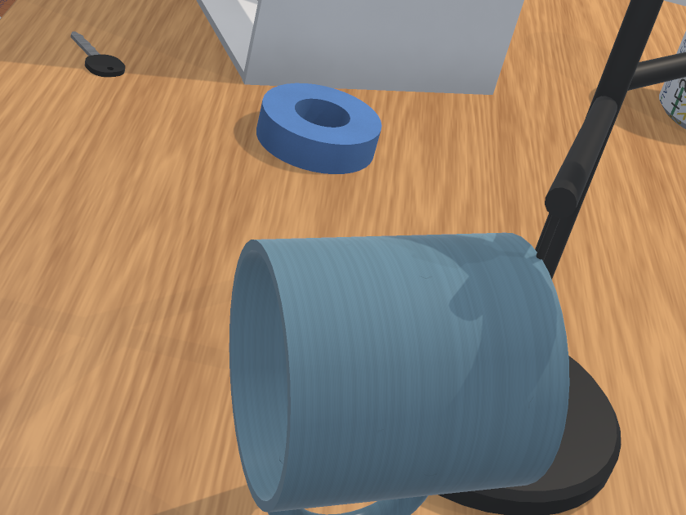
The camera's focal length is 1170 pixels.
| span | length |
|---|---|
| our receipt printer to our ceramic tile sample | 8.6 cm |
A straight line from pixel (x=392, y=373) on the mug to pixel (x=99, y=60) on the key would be 44 cm long.
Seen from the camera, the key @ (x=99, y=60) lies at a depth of 68 cm.
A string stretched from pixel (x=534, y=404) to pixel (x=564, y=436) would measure 18 cm.
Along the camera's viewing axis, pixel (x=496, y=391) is 31 cm out.
